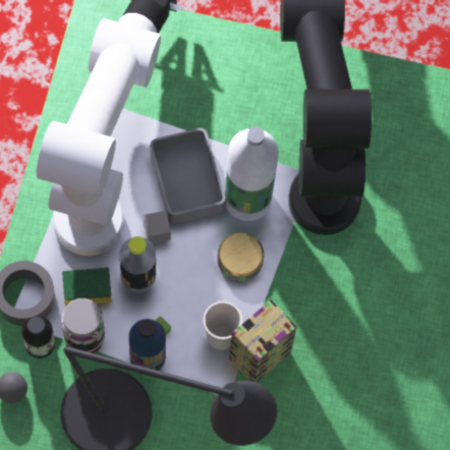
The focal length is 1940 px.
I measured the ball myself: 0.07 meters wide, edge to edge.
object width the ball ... 0.07 meters
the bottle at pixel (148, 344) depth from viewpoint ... 4.38 meters
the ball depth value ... 4.47 meters
